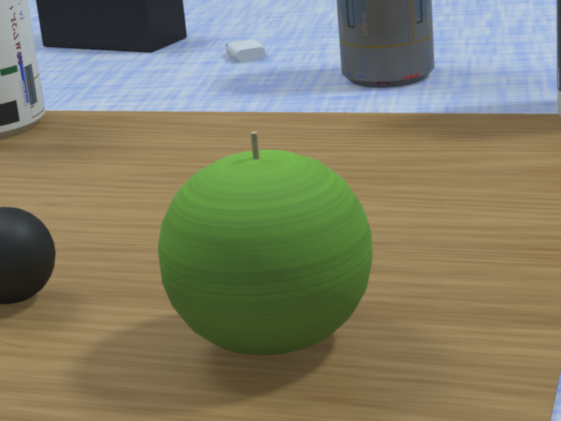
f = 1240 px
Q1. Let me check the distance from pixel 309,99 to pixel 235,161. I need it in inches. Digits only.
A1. 14.4

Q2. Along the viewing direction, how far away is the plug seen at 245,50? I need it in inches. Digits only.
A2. 36.8

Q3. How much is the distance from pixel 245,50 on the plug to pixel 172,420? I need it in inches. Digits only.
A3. 20.9

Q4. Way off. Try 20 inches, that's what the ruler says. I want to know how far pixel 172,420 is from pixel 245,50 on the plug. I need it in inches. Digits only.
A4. 20

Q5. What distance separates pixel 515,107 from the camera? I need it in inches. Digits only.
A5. 29

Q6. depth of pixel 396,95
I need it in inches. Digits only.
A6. 30.8

